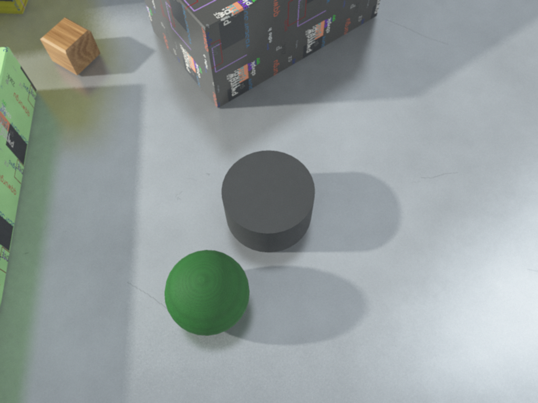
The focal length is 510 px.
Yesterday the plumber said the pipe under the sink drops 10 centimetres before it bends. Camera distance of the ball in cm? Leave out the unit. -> 22.1
